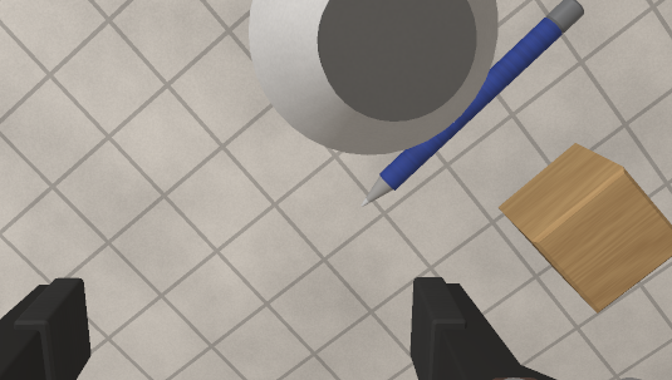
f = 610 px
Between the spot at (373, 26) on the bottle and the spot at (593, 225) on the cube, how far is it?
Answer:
14.6 cm
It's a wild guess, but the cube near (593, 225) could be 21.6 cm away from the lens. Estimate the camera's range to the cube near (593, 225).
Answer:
22.4 cm
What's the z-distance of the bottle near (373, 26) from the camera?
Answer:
11.4 cm
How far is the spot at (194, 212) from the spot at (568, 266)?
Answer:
14.9 cm
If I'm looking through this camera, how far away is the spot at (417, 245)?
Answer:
26.7 cm
